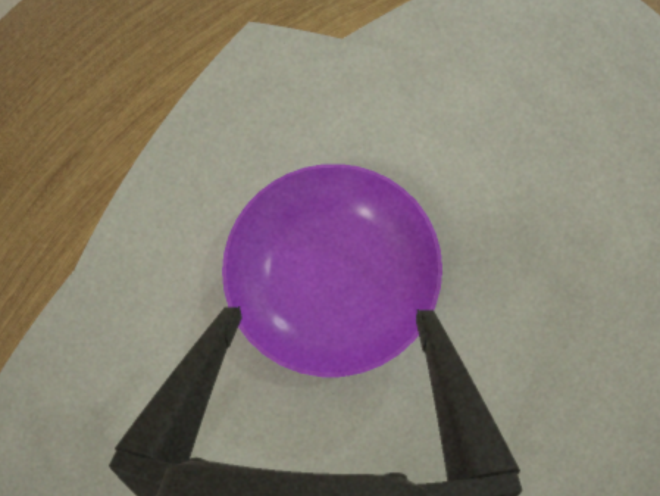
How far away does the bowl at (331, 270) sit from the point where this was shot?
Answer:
25.1 centimeters.
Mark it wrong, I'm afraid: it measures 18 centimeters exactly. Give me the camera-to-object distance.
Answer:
18 centimeters.
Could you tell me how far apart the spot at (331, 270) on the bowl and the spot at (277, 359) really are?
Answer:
5.5 centimeters.
